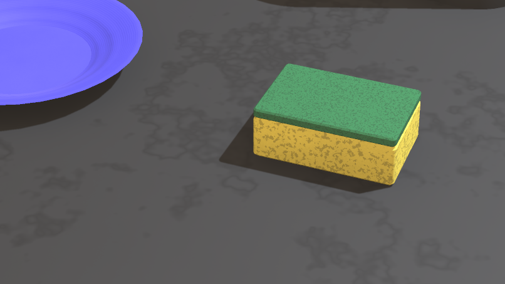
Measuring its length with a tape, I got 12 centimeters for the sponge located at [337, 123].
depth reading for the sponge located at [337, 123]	87 centimeters
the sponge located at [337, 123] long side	12 centimeters
